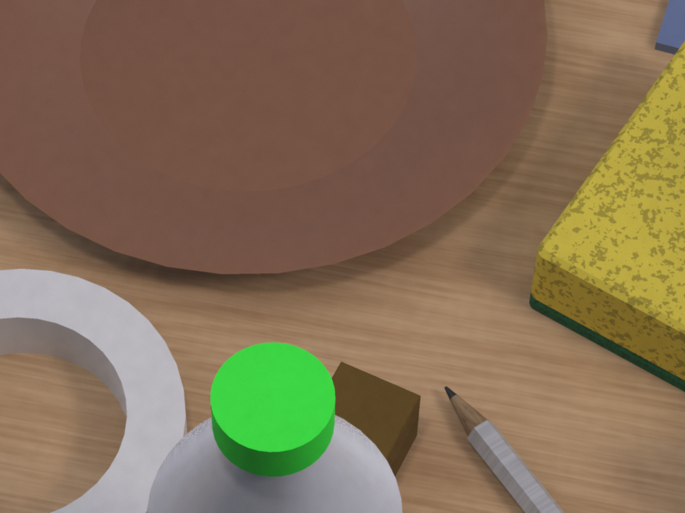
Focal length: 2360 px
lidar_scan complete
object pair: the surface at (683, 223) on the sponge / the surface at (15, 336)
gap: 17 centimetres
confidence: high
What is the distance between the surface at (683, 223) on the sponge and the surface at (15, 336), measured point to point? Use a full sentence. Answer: The segment joining the surface at (683, 223) on the sponge and the surface at (15, 336) has a length of 17 centimetres.
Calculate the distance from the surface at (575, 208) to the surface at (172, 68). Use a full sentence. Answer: A straight line from the surface at (575, 208) to the surface at (172, 68) would be 12.4 centimetres long.
